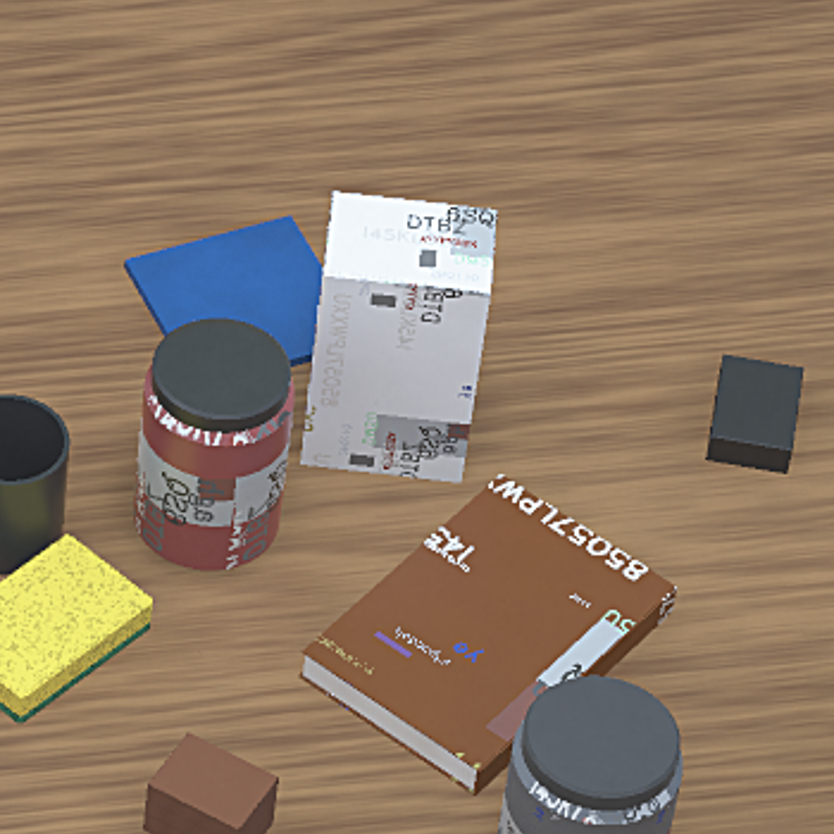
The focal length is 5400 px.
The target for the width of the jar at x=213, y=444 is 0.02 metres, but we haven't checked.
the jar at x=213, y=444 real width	0.08 metres
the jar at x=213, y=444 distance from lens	3 metres
